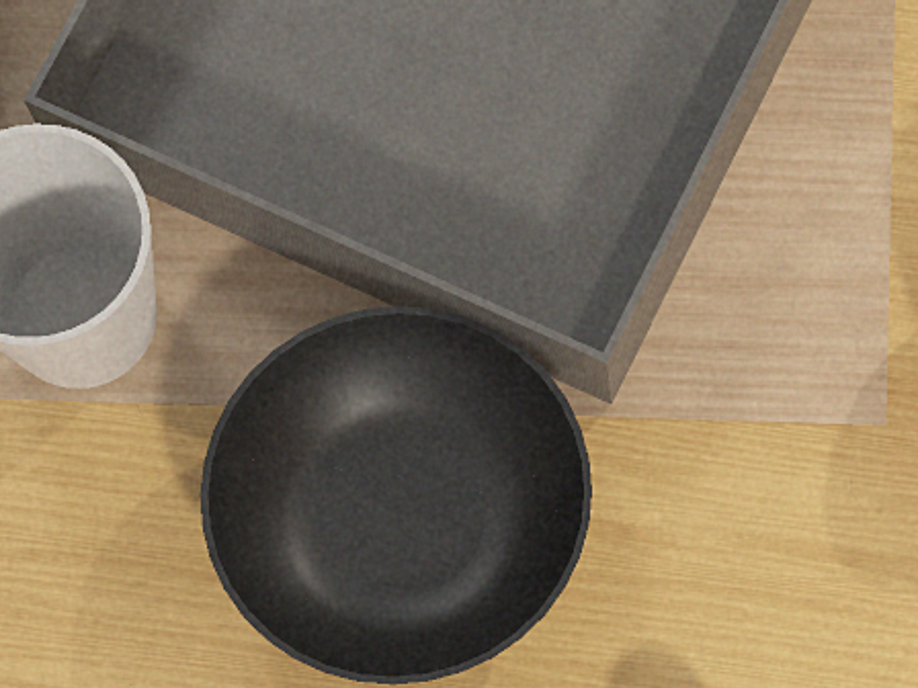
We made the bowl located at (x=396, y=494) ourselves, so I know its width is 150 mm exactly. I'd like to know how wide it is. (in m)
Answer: 0.15
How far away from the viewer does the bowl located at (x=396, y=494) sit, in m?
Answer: 1.39
